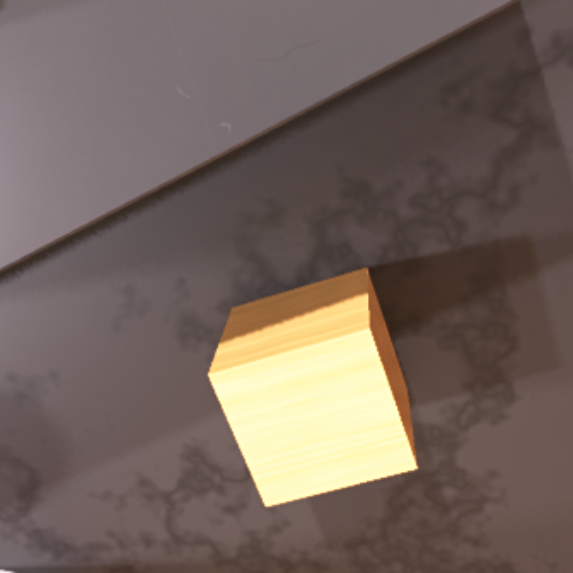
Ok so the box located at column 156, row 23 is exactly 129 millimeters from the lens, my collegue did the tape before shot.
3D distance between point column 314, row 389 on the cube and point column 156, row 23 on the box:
87 millimeters
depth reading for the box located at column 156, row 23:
129 millimeters
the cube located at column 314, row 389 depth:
178 millimeters
